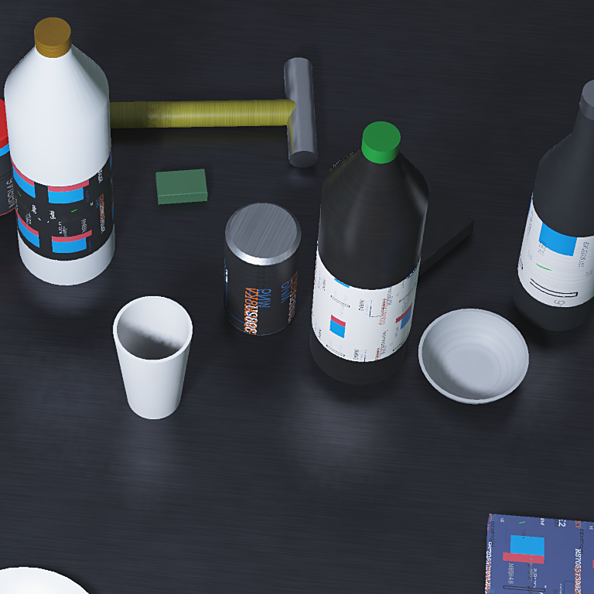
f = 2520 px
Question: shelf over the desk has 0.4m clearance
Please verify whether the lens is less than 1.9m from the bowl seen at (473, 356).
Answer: No

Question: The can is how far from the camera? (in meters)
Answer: 2.17m

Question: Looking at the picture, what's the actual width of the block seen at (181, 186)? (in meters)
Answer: 0.03m

